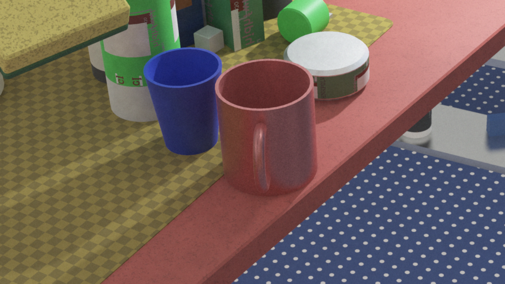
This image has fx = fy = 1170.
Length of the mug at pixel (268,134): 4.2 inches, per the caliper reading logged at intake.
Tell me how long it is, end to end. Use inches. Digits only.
4.2
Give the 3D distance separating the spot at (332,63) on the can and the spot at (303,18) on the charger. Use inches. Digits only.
3.4
